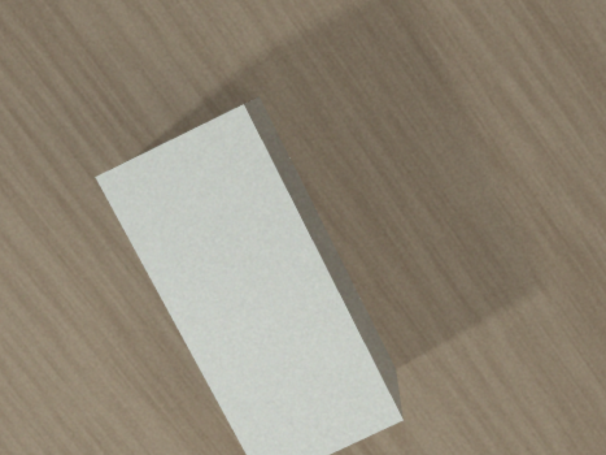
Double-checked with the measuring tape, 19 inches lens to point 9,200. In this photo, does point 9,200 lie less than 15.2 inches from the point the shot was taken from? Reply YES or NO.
NO

